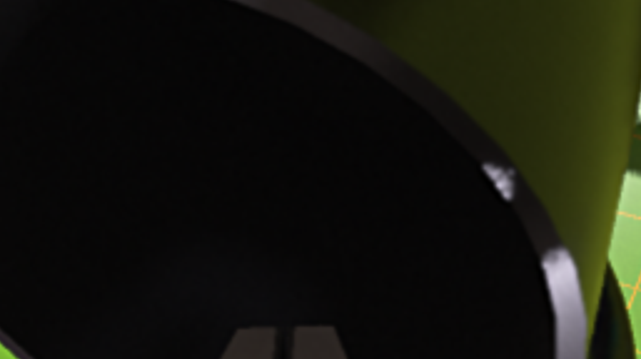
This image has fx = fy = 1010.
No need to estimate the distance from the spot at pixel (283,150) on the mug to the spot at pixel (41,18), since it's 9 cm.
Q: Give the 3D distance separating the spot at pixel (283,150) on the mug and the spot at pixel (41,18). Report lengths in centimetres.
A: 9 cm
